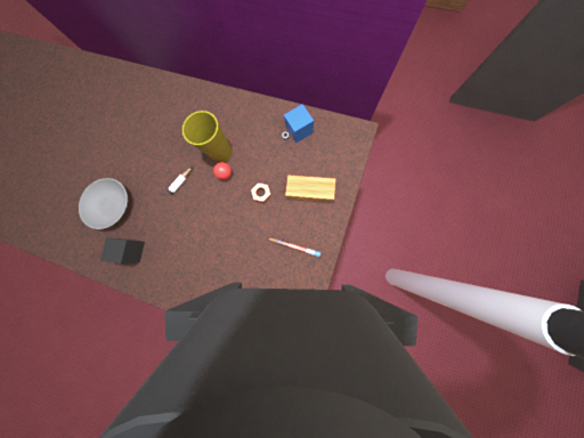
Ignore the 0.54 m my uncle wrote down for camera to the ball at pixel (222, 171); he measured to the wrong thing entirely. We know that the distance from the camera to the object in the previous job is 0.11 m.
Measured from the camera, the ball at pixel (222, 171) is 0.46 m away.
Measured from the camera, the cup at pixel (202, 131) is 0.46 m away.
